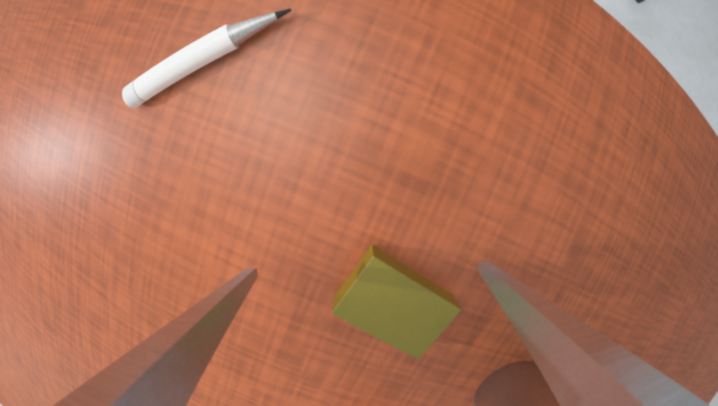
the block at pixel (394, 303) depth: 156 mm
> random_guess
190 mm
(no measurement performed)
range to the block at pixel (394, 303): 156 mm
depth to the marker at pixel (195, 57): 140 mm
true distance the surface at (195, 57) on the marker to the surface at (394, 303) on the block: 165 mm
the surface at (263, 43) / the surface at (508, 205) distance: 162 mm
